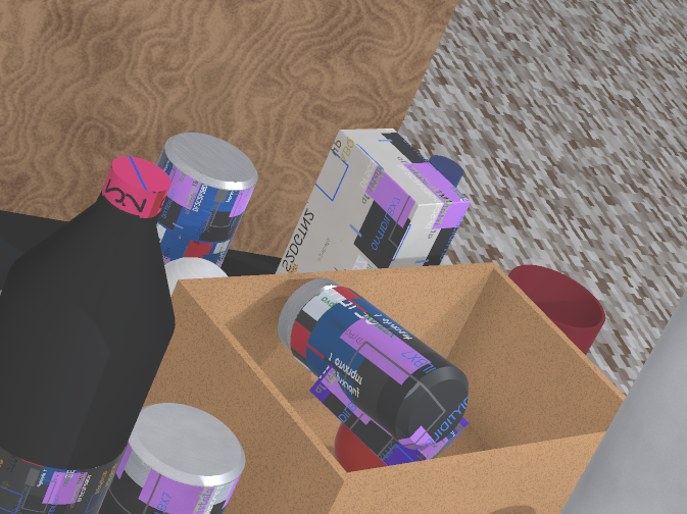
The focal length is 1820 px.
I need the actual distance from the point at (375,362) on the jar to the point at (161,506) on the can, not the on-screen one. 19 centimetres.
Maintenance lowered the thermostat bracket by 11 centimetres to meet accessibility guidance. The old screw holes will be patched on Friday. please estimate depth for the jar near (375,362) 119 centimetres.
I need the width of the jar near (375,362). 6 centimetres.
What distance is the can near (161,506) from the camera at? 106 centimetres.
